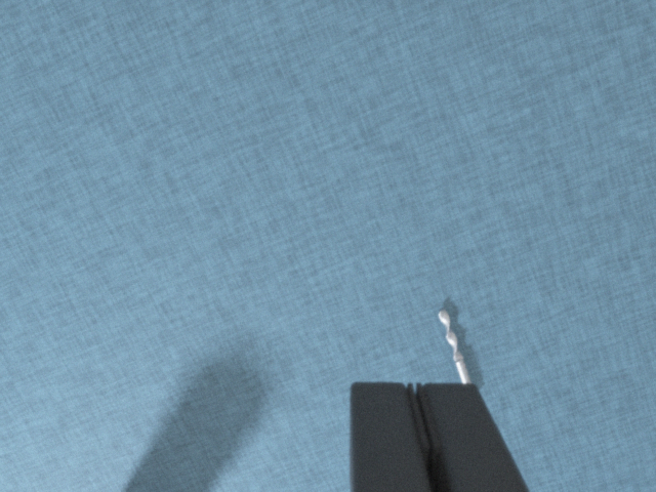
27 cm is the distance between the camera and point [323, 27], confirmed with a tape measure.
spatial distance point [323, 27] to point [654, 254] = 24.1 cm
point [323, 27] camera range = 27 cm
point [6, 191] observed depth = 29.3 cm
